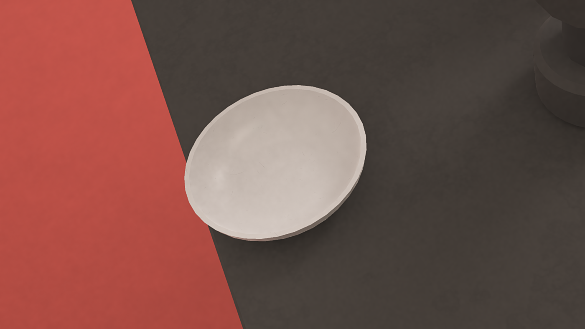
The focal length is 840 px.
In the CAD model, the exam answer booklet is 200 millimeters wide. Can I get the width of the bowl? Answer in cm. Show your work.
Depth ≈ 48.2 cm
Edges: (190, 203), (362, 124)
Size in the image = √((362 − 190)² + (203 − 124)²) = 189 px
True size = depth × size in the image / focal length = 48.2 × 189 / 840 = 10.8 cm
